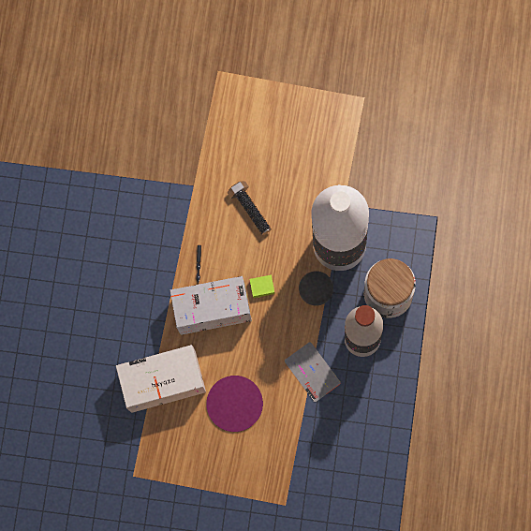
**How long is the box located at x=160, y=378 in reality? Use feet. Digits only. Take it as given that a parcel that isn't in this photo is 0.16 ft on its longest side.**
0.4

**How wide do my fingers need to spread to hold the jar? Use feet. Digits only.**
0.3

